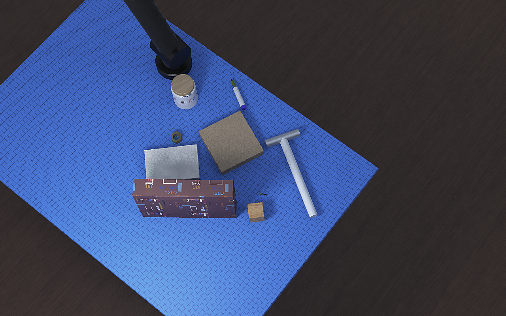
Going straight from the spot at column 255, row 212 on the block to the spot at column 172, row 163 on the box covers 31 cm.
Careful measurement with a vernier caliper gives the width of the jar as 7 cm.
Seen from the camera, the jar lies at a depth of 240 cm.
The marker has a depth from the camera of 249 cm.
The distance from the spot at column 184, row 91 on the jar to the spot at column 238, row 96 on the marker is 18 cm.
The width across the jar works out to 7 cm.
